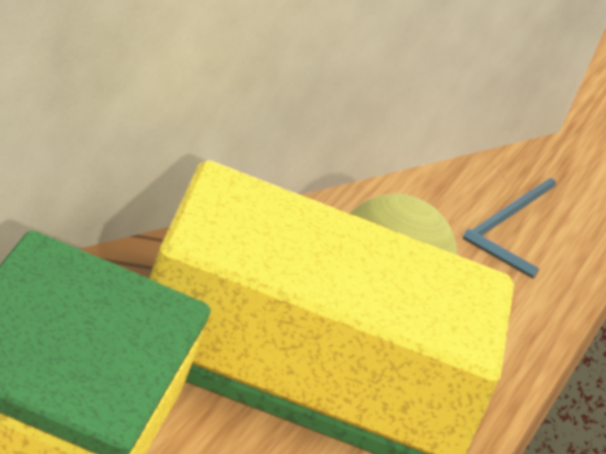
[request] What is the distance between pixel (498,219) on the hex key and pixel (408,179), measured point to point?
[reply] About 0.037 m
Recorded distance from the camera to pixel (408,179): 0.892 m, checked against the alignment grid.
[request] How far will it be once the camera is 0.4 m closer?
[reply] 0.492 m
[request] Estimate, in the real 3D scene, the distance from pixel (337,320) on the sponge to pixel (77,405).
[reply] About 0.101 m
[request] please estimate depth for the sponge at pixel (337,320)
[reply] About 0.7 m
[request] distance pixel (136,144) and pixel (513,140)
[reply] About 0.237 m
